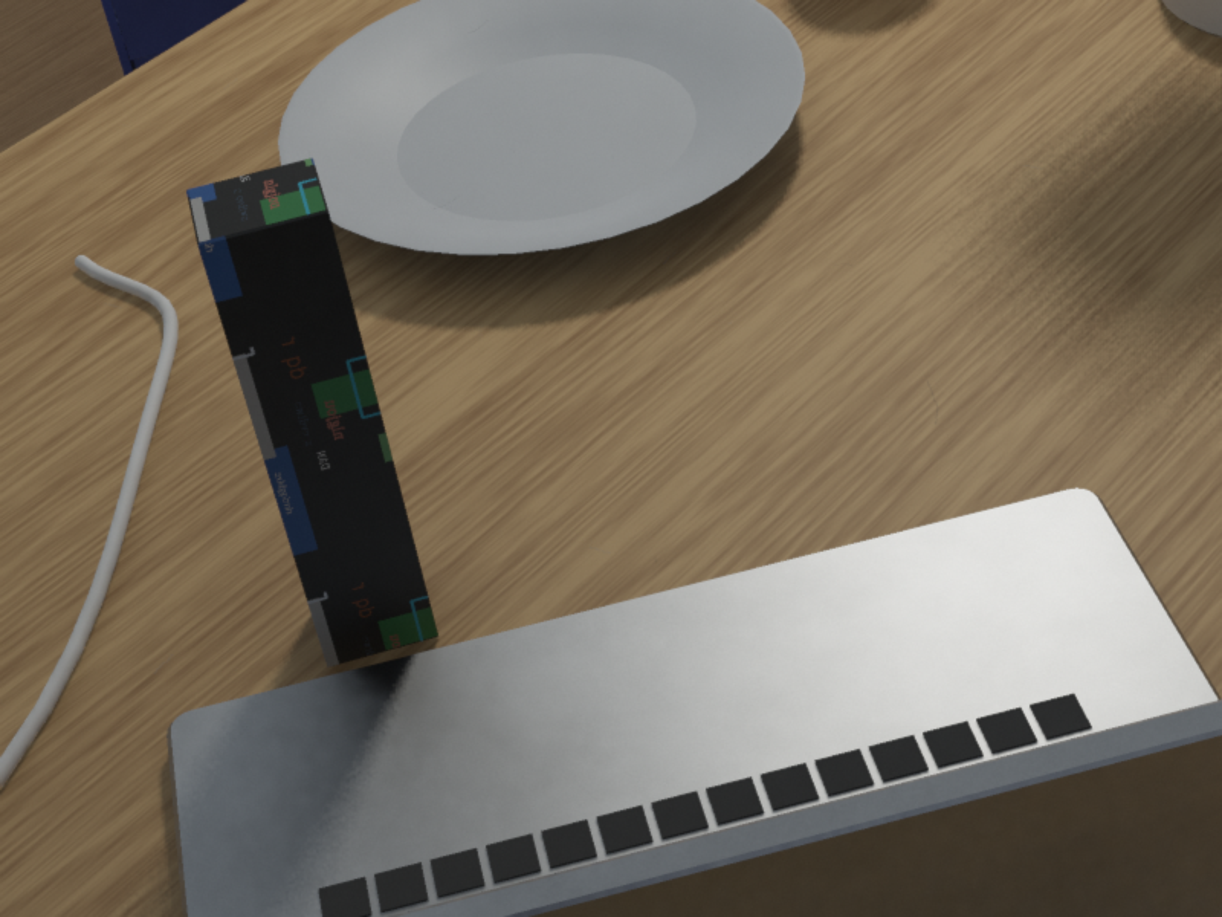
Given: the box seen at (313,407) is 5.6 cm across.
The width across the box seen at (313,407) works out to 5.6 cm.
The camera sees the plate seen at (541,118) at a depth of 144.8 cm.
